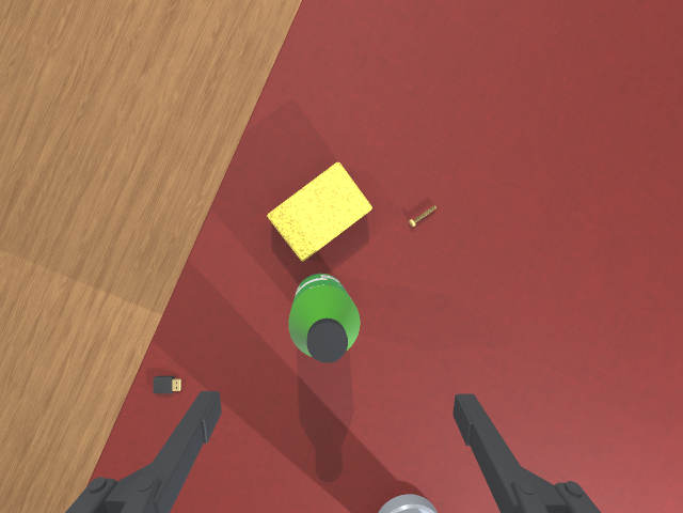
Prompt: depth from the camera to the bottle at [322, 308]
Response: 275 mm

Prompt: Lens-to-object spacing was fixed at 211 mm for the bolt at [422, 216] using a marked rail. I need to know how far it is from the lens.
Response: 211 mm

